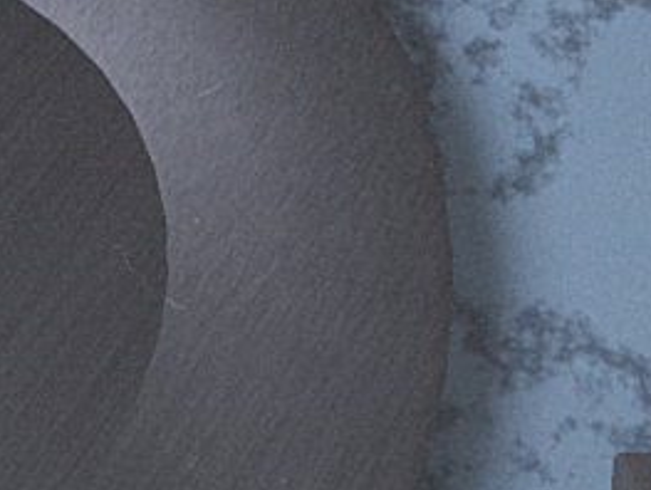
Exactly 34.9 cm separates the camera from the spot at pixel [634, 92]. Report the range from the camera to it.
That's 34.9 cm.
